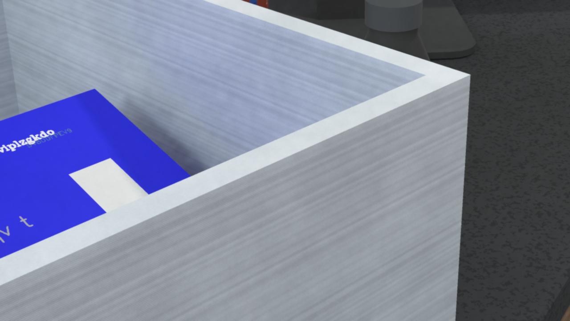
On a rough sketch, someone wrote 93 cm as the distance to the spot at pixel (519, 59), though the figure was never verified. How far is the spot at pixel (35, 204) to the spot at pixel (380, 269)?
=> Looks like 18.3 cm.
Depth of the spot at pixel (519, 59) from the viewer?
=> Around 92.3 cm.
